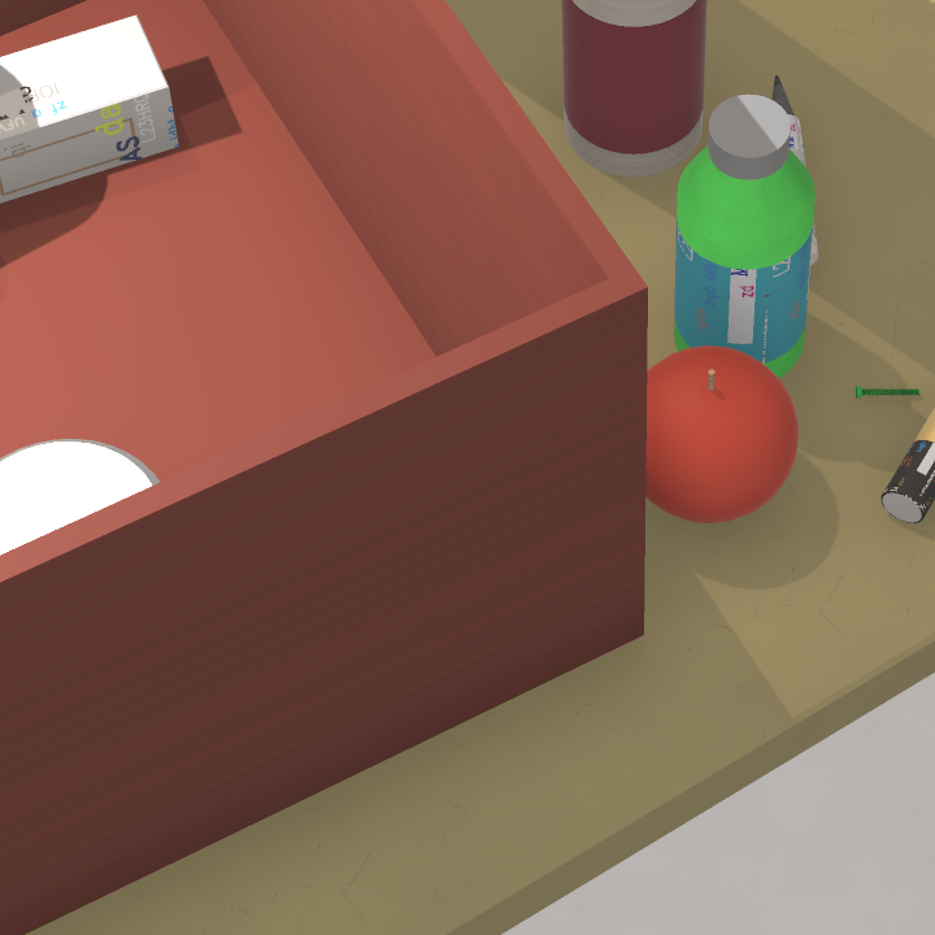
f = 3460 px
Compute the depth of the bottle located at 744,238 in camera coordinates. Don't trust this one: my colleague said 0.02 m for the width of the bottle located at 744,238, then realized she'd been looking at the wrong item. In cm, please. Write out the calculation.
Real span ≈ 5.0 cm
Edge pixels: (677, 229), (810, 239)
Apparent span = √((810 − 677)² + (239 − 229)²) = 133 px
Depth = focal length × real span / apparent span = 3460 × 5.0 / 133 = 130.1 cm
